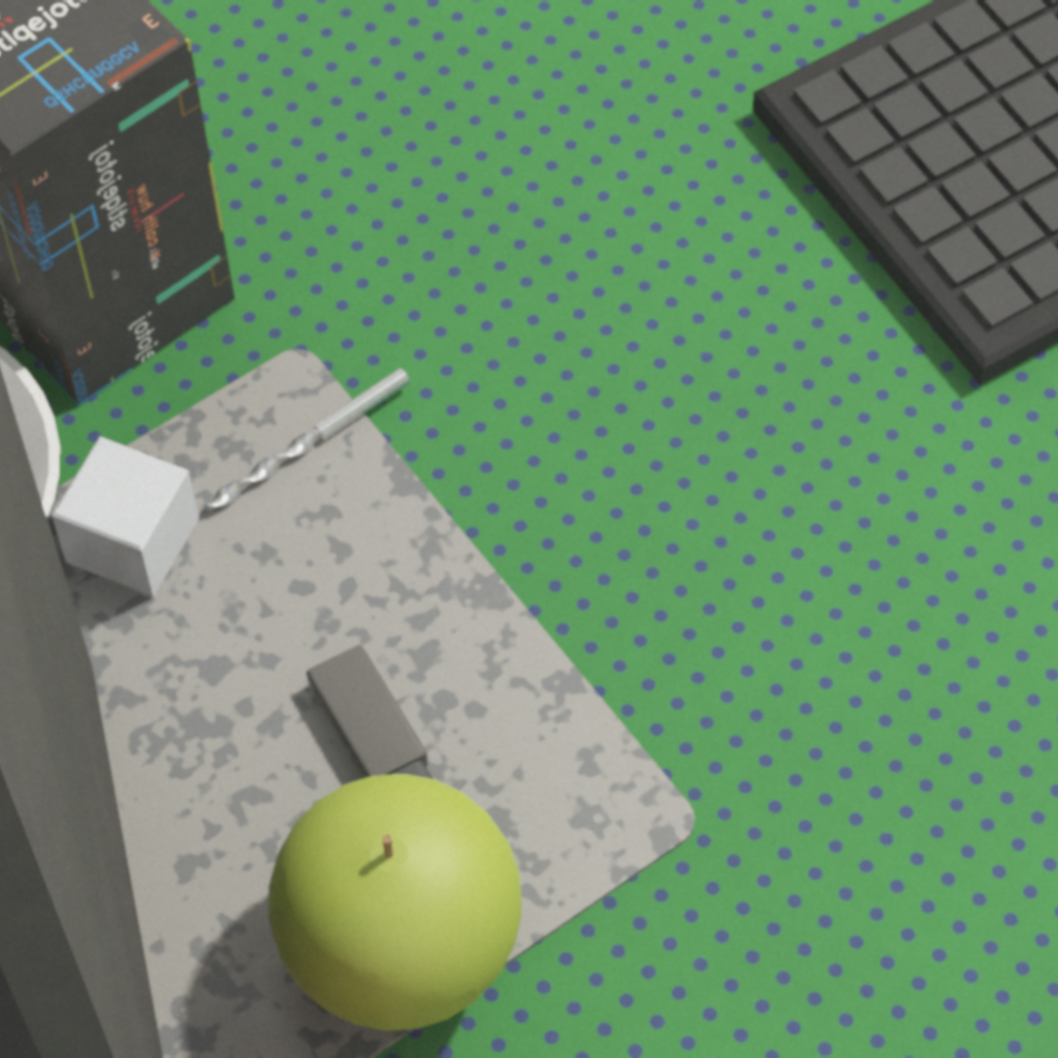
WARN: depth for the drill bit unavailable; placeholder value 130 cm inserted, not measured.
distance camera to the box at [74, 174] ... 85.2 cm
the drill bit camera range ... 92.5 cm
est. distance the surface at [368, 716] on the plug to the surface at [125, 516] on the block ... 9.4 cm
